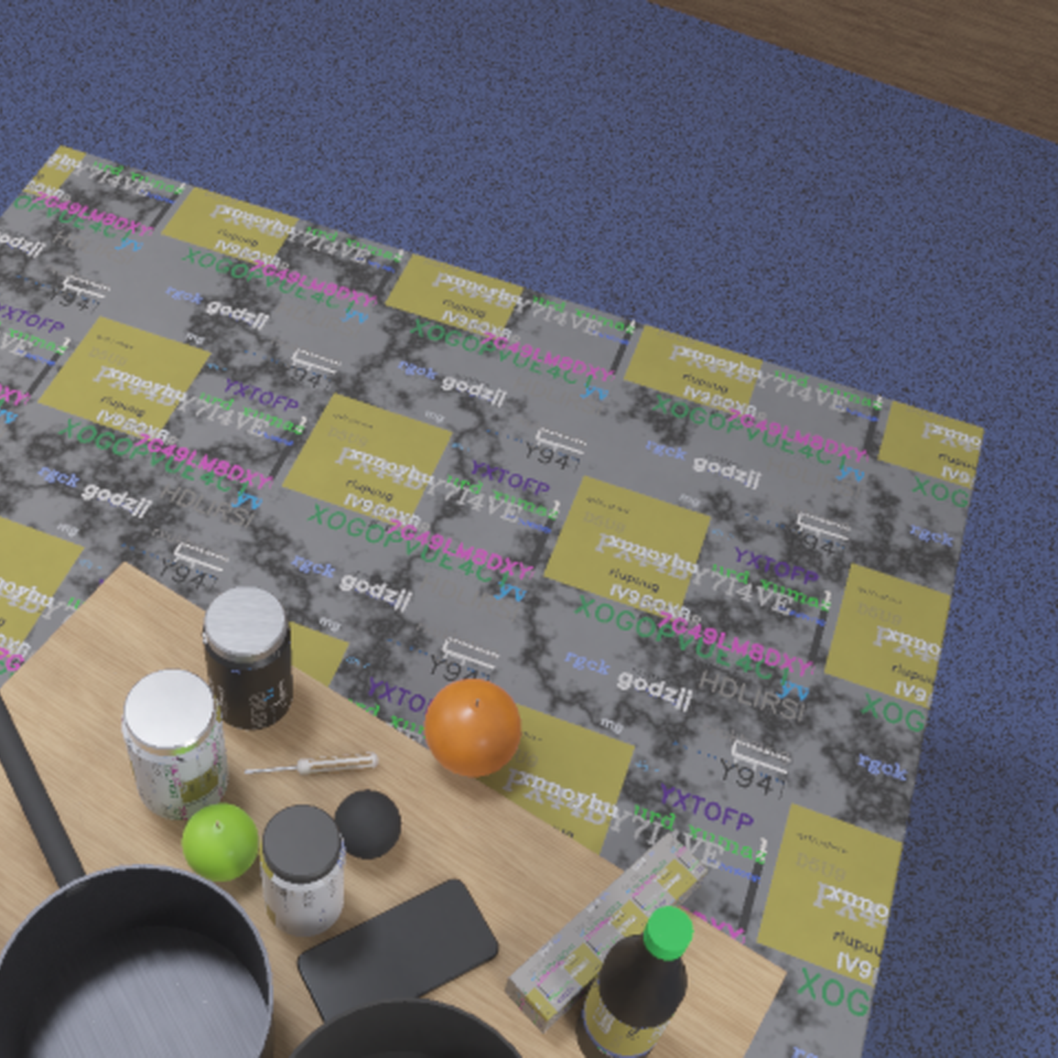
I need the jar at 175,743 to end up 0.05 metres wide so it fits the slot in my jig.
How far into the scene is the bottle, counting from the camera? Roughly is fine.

0.97 metres

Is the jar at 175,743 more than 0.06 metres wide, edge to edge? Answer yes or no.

Yes

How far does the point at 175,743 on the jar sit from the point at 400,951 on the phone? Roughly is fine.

0.25 metres

